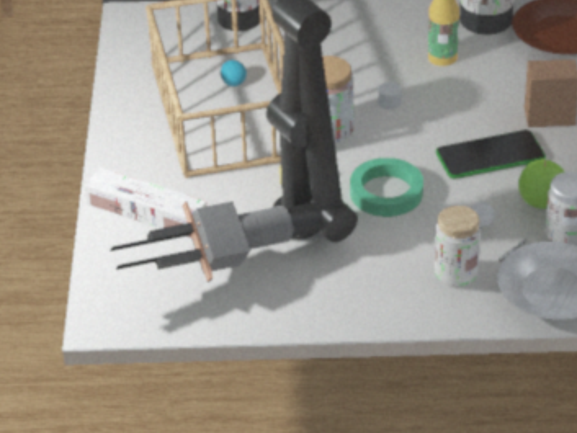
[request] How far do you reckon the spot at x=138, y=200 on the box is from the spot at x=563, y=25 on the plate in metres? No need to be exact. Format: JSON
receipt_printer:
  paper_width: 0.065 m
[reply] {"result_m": 0.8}
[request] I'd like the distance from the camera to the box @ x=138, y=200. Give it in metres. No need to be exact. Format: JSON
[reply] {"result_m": 2.7}
